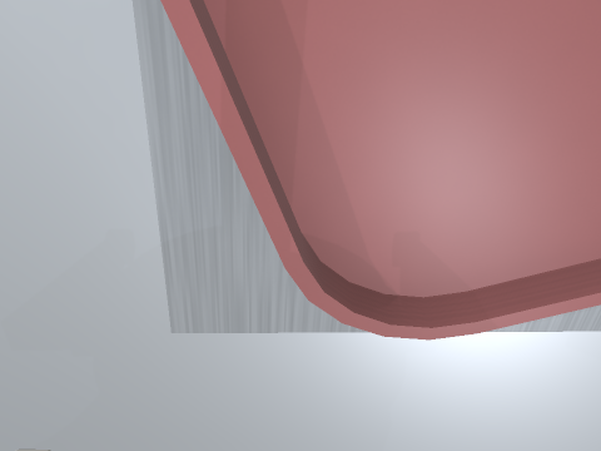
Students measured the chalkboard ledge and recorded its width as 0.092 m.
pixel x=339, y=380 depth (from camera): 0.266 m
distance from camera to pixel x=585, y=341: 0.257 m
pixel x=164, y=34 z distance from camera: 0.169 m
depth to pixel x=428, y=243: 0.216 m
